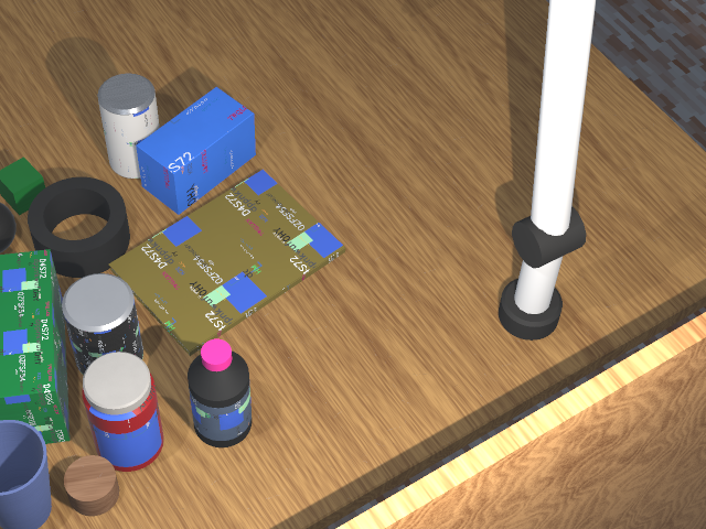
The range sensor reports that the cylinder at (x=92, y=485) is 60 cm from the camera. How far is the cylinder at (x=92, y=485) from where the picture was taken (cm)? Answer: 60 cm.
